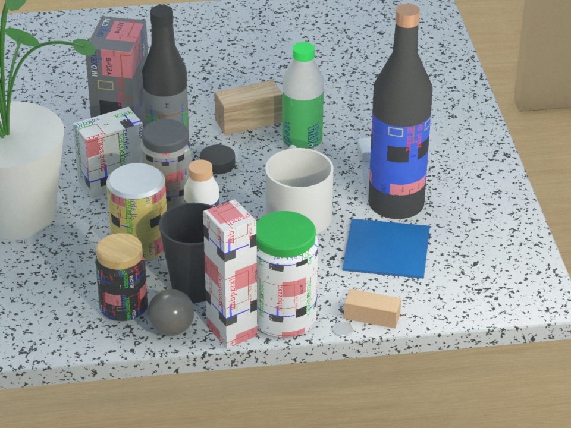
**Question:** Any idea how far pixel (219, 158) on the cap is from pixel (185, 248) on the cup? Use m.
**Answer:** roughly 0.31 m

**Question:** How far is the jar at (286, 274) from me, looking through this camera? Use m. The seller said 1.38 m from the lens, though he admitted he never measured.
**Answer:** roughly 1.94 m

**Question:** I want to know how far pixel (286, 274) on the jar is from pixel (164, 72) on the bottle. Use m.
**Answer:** roughly 0.4 m

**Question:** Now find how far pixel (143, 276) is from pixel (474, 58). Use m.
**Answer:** roughly 0.75 m

